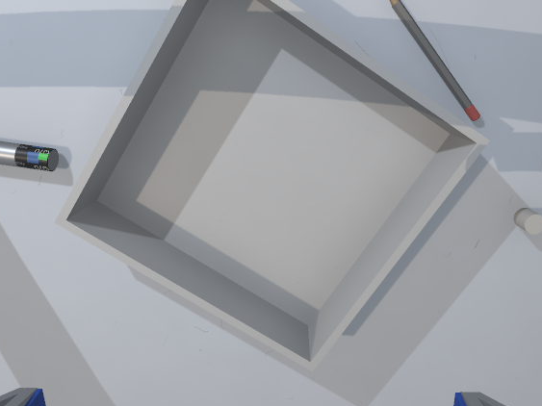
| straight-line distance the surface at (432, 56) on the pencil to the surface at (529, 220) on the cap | 14.9 centimetres |
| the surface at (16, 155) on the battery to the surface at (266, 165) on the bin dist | 19.1 centimetres |
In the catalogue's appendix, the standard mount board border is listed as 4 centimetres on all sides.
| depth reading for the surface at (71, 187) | 38.4 centimetres |
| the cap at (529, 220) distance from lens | 35.6 centimetres |
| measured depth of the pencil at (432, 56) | 33.8 centimetres |
